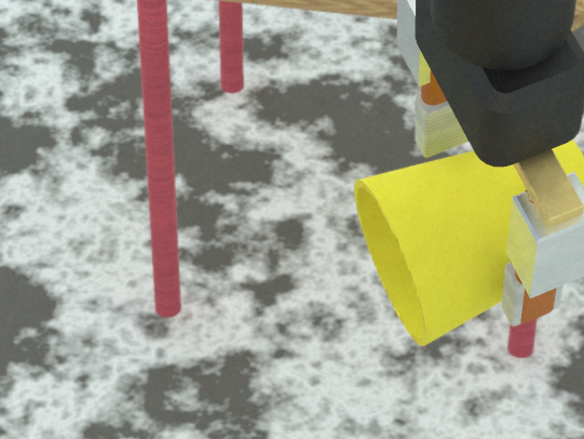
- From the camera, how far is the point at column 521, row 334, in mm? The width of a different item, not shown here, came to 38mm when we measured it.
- 2113mm.
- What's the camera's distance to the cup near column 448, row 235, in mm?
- 720mm.
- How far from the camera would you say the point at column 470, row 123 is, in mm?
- 640mm.
